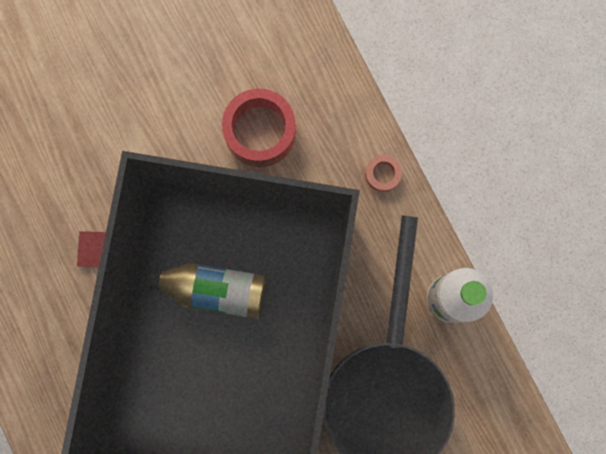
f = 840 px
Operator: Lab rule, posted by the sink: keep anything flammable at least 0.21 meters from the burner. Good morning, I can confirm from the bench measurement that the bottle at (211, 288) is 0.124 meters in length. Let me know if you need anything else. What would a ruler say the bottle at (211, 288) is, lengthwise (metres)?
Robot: 0.124 meters
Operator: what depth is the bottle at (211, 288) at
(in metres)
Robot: 0.891 meters
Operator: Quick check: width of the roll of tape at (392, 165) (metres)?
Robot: 0.039 meters
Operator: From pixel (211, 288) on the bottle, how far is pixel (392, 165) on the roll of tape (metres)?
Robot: 0.246 meters
